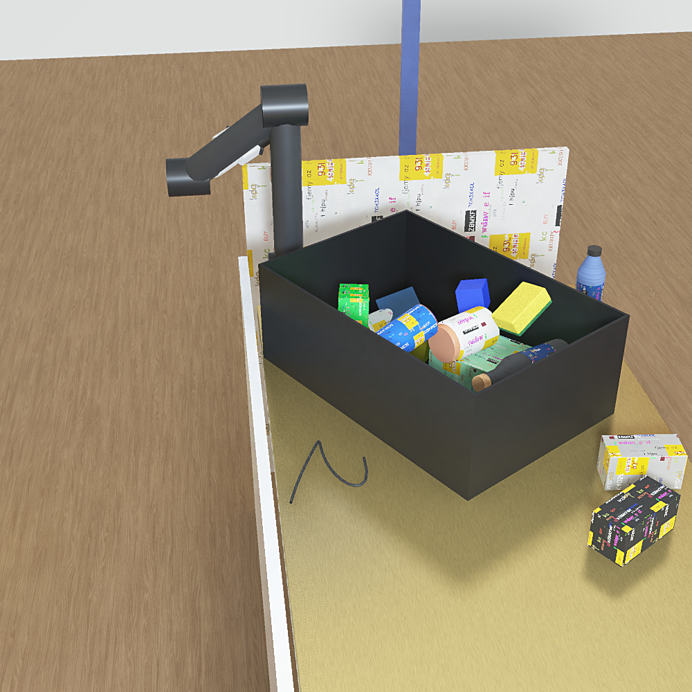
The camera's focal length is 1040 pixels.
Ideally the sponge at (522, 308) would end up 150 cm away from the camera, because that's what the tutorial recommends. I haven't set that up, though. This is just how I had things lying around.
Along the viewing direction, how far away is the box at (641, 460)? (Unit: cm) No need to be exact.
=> The distance from the camera to the box at (641, 460) is 178 cm.
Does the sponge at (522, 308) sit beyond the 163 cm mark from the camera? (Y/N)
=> Y.
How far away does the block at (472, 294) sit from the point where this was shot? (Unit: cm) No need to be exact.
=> The block at (472, 294) has a depth from the camera of 204 cm.
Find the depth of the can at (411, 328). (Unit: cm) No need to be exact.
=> The can at (411, 328) sits 191 cm from the camera.
